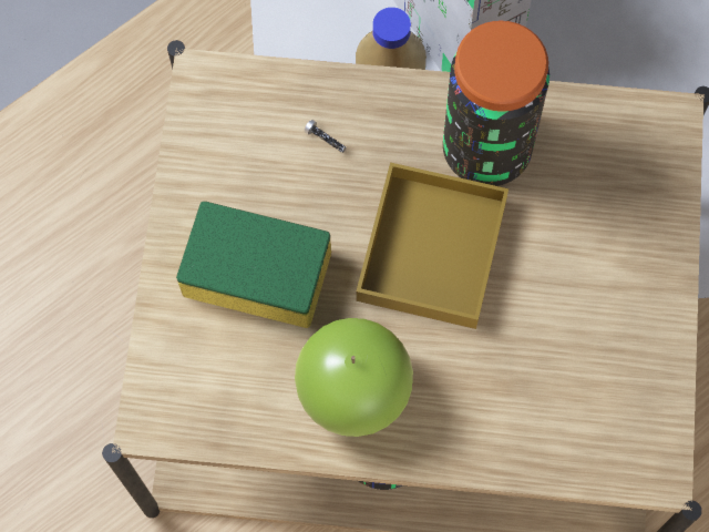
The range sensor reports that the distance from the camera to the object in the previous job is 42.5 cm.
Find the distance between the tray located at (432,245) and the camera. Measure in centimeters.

112

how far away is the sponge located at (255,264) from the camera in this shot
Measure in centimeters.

107.9

